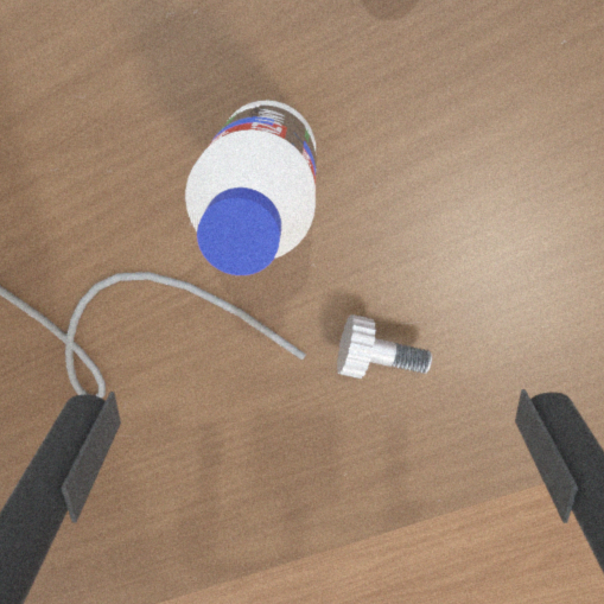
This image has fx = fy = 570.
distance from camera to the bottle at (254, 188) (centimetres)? 21.2 centimeters.
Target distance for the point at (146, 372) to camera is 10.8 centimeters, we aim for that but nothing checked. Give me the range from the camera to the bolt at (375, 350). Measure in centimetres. 35.1 centimeters.
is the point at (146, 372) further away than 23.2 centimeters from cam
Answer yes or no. Yes.
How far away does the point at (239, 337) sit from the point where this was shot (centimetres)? 38 centimeters.
